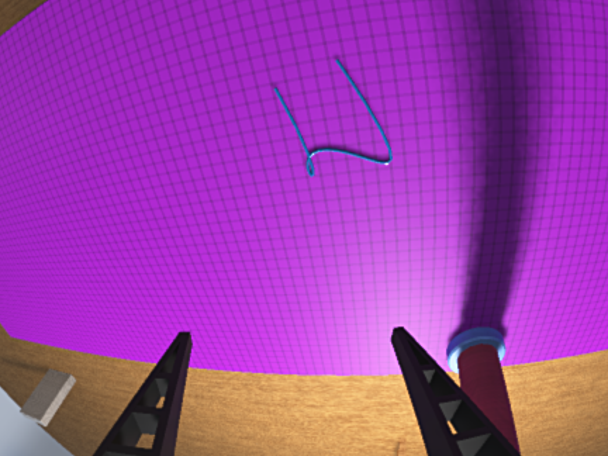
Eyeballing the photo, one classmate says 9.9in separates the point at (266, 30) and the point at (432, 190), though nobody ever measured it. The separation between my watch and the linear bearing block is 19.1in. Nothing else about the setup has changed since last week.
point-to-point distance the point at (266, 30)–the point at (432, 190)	9.1in
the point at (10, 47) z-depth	12.9in
